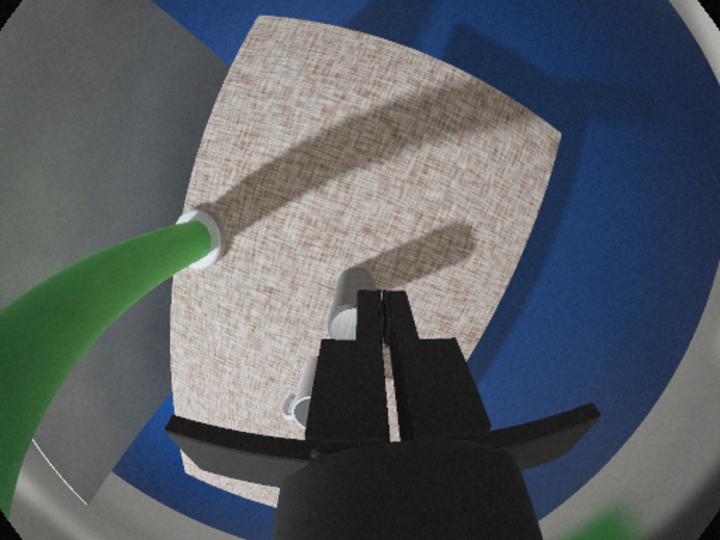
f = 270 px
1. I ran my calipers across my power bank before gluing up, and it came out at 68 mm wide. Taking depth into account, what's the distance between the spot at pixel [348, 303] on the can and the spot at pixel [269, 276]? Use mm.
176 mm
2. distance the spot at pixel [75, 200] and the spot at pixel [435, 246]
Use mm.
612 mm
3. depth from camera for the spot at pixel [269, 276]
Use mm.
376 mm
